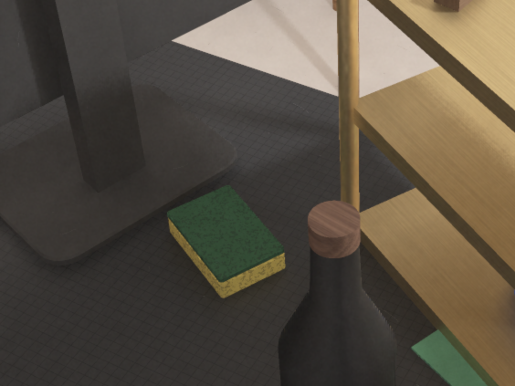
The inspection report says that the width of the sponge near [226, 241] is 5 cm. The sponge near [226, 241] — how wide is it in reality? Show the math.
Actual size = 5.0 cm (your figure)
So the width is 5.0 cm.
